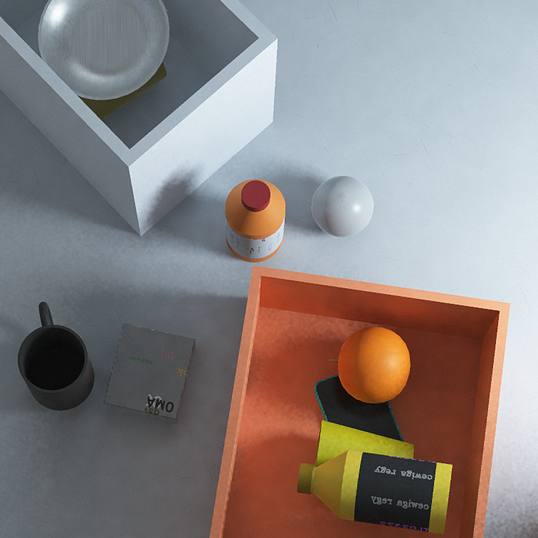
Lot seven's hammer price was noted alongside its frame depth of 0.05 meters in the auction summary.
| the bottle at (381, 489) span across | 0.07 meters |
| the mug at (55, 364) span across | 0.09 meters |
